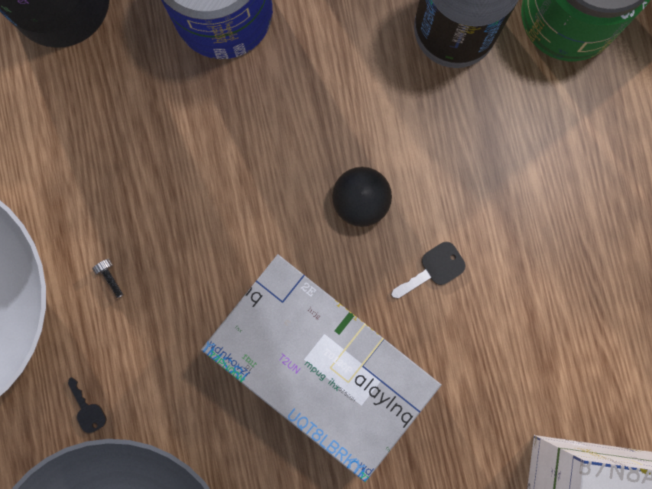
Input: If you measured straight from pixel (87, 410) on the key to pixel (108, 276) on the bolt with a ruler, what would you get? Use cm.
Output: About 9.8 cm
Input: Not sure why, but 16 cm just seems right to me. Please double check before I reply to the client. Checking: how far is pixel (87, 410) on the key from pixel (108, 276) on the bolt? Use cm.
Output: About 9.8 cm
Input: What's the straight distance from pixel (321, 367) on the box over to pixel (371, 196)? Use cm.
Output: About 12.5 cm
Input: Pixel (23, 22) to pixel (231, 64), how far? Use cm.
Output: About 15.1 cm
